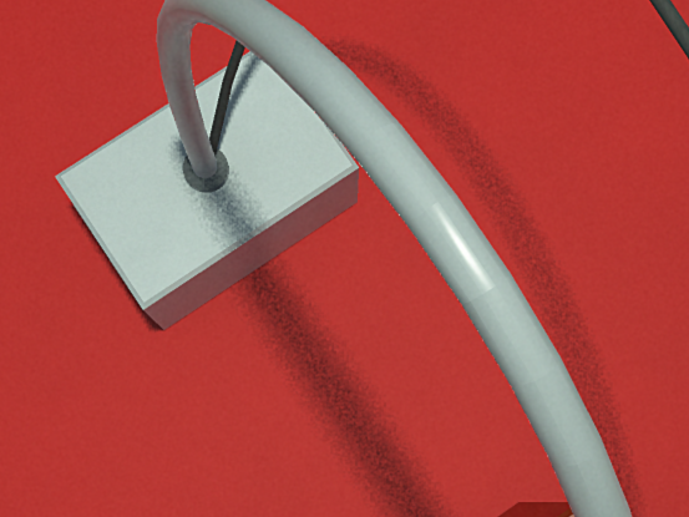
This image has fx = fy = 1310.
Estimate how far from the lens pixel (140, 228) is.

Around 534mm.

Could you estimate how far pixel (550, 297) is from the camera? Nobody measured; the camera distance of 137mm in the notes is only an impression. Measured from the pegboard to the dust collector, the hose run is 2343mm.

597mm or so.

